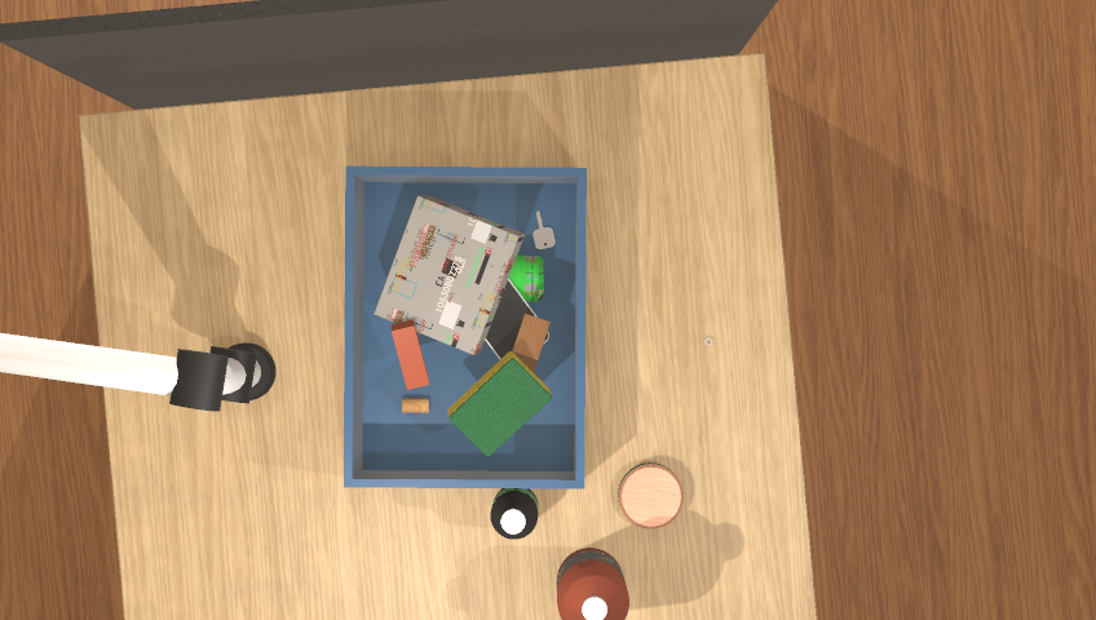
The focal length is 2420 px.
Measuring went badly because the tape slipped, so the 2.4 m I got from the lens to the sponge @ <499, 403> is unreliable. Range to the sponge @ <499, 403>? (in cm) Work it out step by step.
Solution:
Physical size ≈ 11.5 cm
Edges: (466, 435), (533, 372)
Size in the image = √((533 - 466)² + (435 - 372)²) = 92 px
Depth = focal length · physical size / size in the image = 2420 · 11.5 / 92 = 302.5 cm
